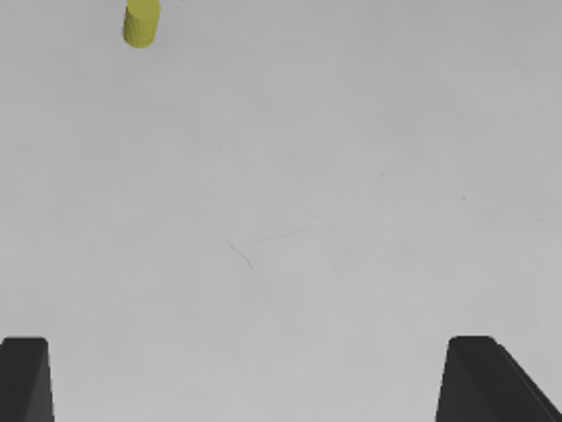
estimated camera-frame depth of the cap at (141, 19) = 12.4 inches
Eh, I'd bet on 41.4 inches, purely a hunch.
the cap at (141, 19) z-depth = 12.4 inches
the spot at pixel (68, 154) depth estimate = 12 inches
